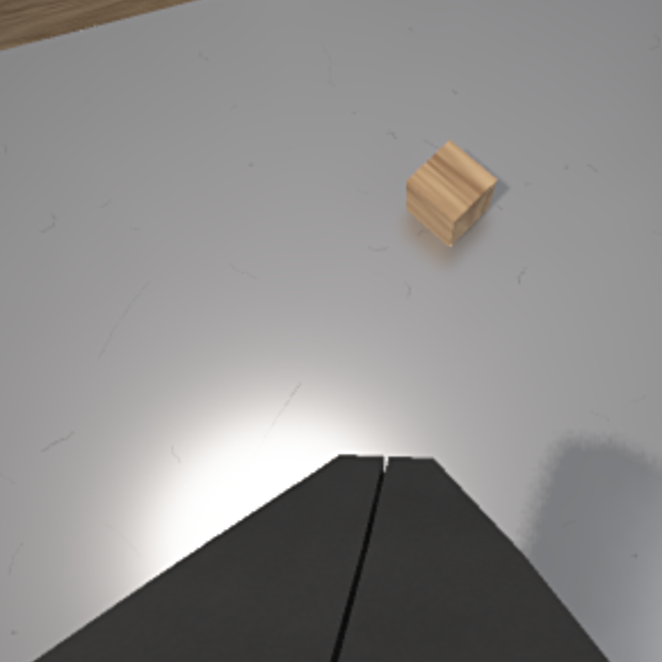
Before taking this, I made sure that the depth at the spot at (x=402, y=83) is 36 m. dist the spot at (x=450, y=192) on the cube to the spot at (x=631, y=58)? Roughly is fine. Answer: Looks like 15 centimeters.
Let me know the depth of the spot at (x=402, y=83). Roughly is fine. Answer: 36 m can't be right. It looks like about 36 centimeters.
